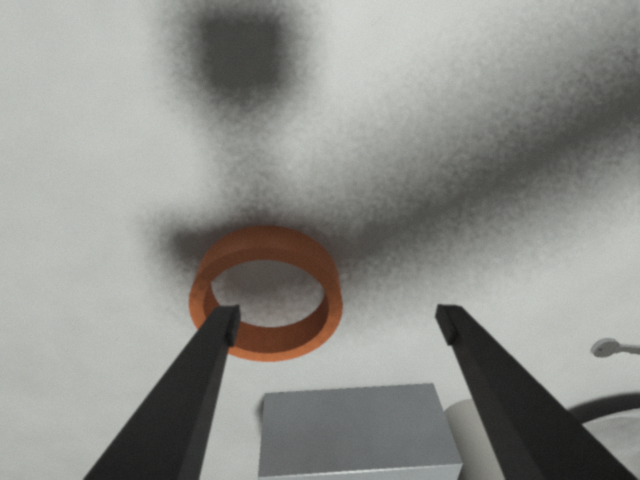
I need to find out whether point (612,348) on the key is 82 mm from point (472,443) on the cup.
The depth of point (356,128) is 192 mm.
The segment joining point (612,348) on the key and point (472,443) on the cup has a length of 134 mm.
